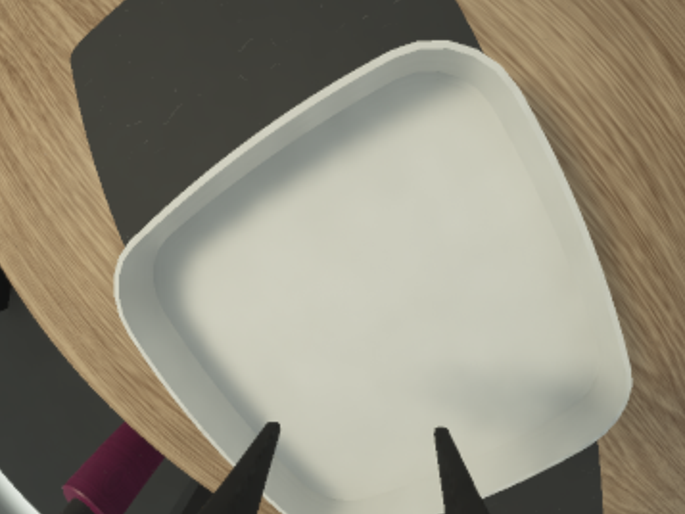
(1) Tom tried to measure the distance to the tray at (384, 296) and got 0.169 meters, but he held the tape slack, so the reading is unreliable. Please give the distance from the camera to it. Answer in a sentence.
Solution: The camera is 0.206 meters from the tray at (384, 296).
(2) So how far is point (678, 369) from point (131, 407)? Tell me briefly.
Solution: About 0.467 meters, straight-line.
